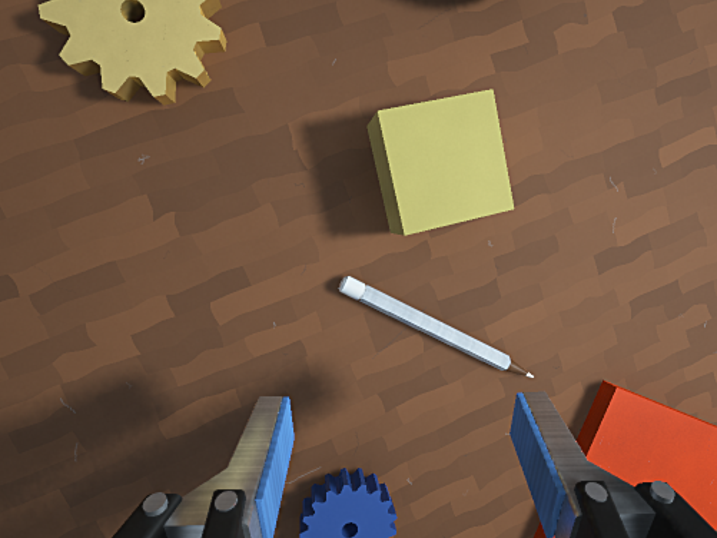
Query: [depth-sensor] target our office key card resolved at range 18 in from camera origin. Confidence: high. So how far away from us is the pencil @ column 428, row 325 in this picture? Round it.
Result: 7 in
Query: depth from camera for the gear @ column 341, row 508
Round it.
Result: 7 in
